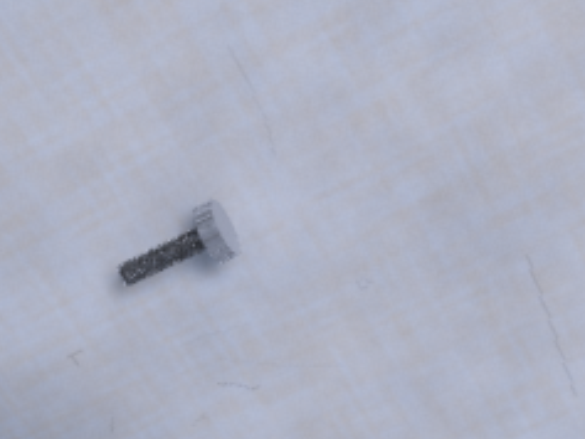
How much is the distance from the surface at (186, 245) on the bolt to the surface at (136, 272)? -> 1.4cm
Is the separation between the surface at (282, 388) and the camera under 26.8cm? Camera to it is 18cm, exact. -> yes
